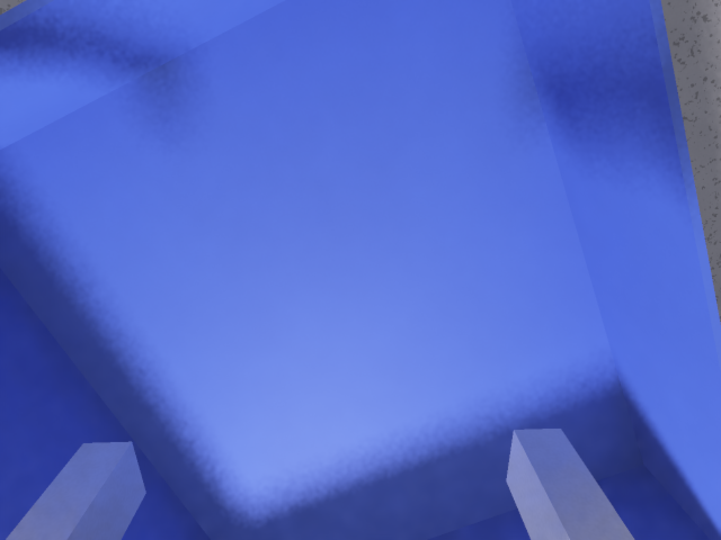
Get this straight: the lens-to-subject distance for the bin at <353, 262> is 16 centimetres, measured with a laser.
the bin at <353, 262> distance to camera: 16 centimetres
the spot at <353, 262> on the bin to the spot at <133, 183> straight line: 8.5 centimetres
